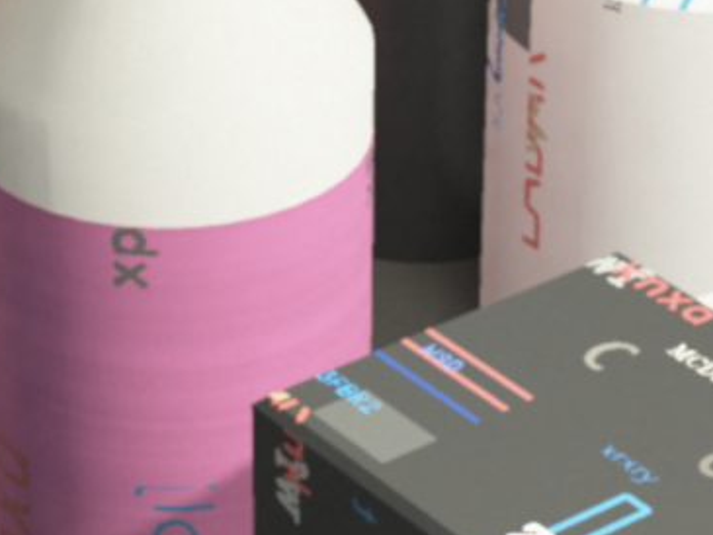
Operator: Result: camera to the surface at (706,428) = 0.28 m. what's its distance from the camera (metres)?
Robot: 0.28 m
